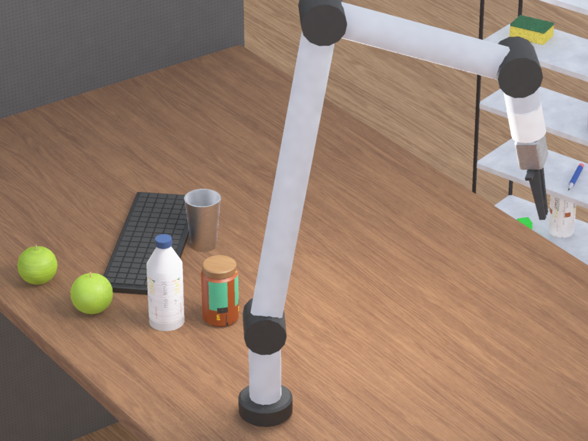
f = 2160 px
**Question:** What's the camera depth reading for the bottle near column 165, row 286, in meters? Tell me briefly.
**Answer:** The camera is separated from the bottle near column 165, row 286 by 3.87m.

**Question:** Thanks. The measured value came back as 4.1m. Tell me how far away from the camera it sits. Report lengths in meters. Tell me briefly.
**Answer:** The bottle near column 165, row 286 has a depth from the camera of 4.1m.

